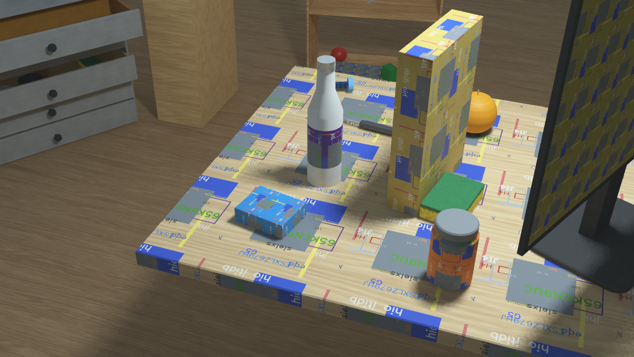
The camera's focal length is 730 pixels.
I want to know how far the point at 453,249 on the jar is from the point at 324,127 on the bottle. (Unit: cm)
31.7 centimetres
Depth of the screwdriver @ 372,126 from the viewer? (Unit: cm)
142.2 centimetres
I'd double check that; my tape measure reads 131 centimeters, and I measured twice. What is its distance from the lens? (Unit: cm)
131 centimetres
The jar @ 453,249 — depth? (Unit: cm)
93.5 centimetres
